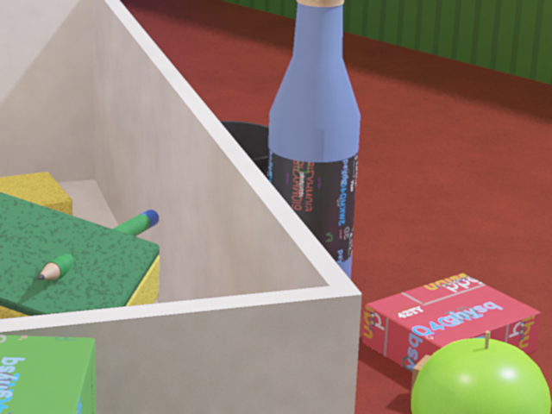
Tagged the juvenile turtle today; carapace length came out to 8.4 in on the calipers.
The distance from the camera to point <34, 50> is 44 in.
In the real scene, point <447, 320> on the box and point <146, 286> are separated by 10.3 in, point to point.
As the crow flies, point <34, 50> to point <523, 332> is 18.2 in.
